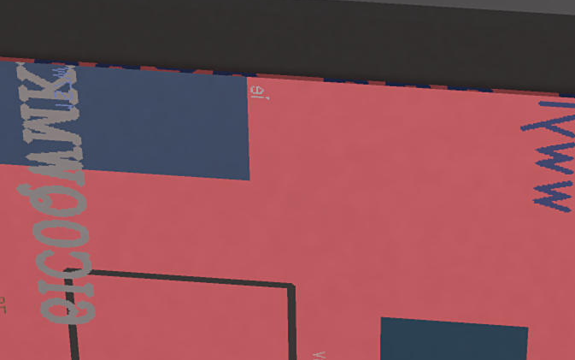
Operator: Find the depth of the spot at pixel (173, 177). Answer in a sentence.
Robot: Measured from the camera, the spot at pixel (173, 177) is 0.333 metres away.
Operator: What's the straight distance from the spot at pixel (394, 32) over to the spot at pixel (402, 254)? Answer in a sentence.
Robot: The segment joining the spot at pixel (394, 32) and the spot at pixel (402, 254) has a length of 0.029 metres.
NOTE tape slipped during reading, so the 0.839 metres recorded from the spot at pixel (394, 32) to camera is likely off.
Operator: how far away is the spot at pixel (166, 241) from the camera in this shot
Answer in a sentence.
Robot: The spot at pixel (166, 241) has a depth from the camera of 0.34 metres.
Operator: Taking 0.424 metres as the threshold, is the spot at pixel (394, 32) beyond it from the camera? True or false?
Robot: False.
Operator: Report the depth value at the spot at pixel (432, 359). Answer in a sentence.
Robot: The range from the camera to the spot at pixel (432, 359) is 0.349 metres.
